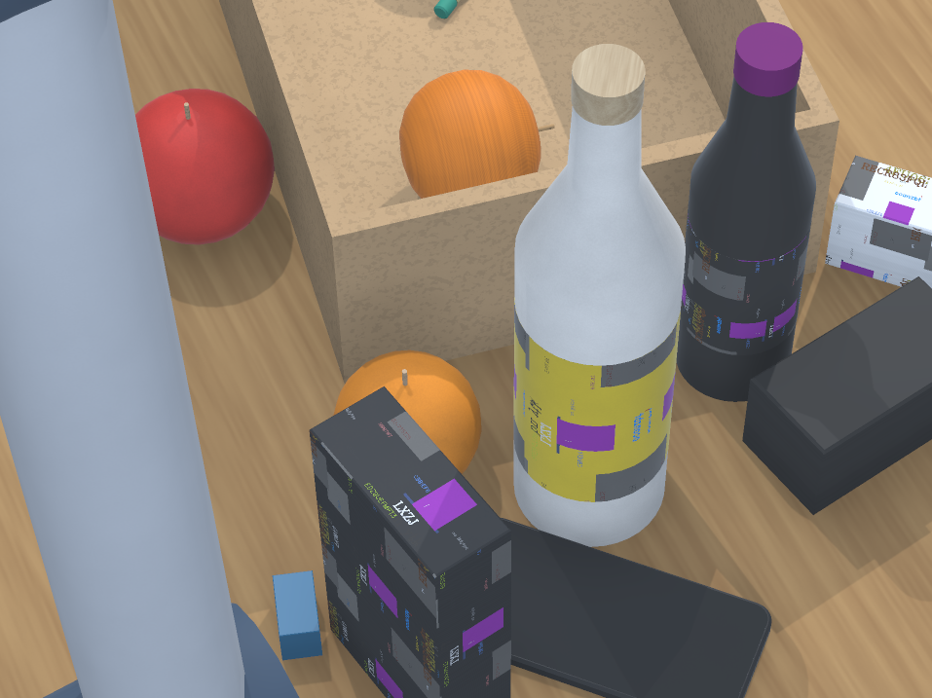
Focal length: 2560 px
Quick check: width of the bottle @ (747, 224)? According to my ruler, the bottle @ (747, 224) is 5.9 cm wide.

In reality, the bottle @ (747, 224) is 5.9 cm wide.

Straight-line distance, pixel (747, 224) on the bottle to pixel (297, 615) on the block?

The vector from pixel (747, 224) on the bottle to pixel (297, 615) on the block has a length of 28.4 cm.

